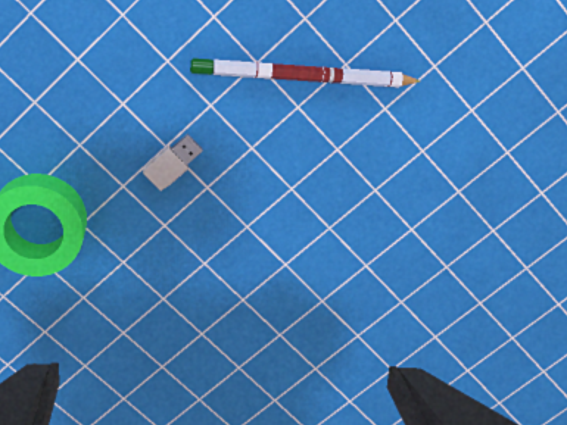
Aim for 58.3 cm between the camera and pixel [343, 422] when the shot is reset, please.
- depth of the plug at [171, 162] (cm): 37
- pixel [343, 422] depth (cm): 46.1
